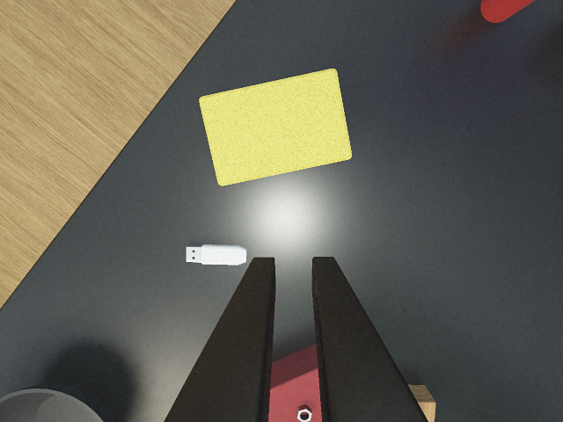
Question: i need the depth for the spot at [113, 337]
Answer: roughly 11.1 in

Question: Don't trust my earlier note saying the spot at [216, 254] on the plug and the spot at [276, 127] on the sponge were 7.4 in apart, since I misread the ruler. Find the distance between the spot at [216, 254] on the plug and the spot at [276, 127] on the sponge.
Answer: roughly 4.1 in

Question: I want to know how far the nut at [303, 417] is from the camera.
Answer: roughly 9.9 in

